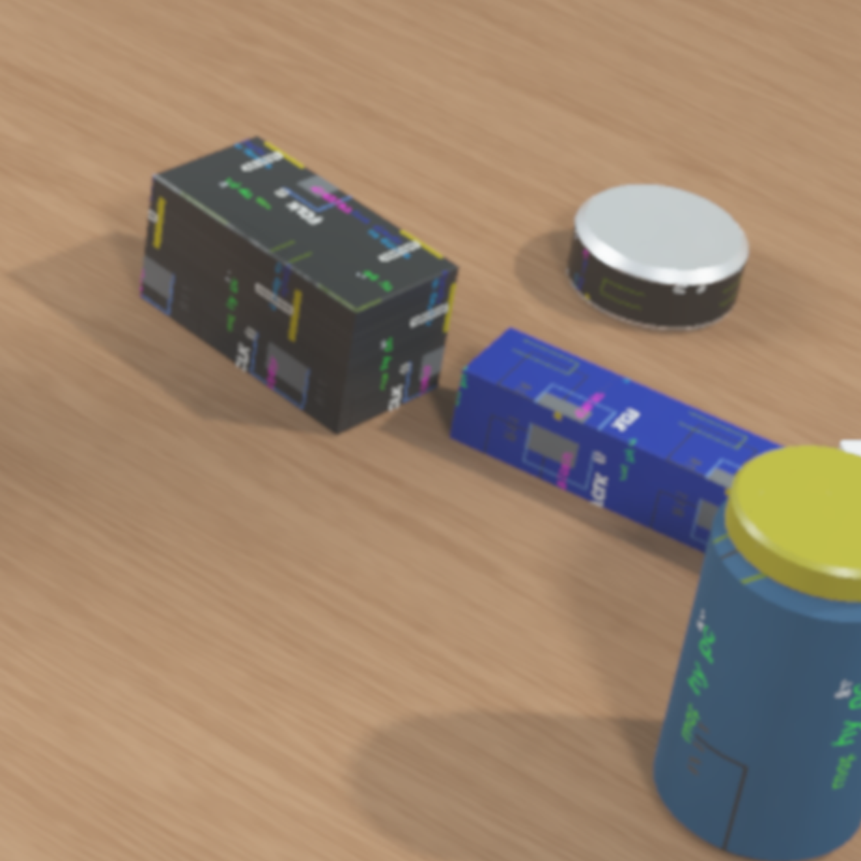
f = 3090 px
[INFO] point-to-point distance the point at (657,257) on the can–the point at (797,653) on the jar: 385 millimetres
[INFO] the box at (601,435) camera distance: 1342 millimetres
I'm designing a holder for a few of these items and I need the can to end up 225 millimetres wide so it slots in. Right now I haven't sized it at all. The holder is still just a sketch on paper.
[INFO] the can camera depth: 1471 millimetres
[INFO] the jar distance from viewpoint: 1125 millimetres
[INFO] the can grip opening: 82 millimetres
